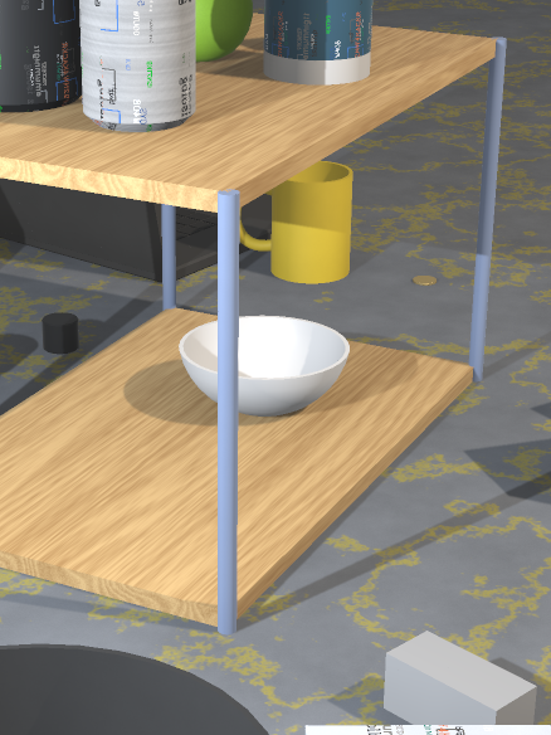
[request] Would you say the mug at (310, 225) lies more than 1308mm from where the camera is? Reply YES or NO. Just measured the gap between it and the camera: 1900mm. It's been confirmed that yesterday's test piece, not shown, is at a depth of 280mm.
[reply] YES
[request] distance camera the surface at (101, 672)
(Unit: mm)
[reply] 940
